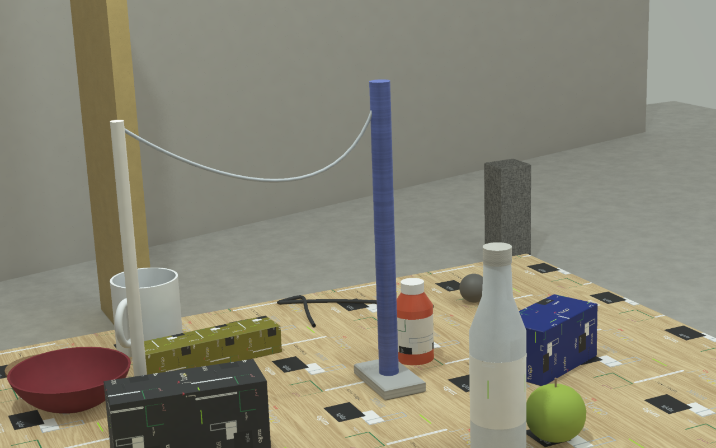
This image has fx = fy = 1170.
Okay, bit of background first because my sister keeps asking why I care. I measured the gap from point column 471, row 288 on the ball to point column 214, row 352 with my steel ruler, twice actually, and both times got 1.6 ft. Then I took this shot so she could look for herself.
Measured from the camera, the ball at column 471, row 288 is 6.7 ft away.
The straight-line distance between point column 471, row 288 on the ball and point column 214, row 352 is 1.6 ft.
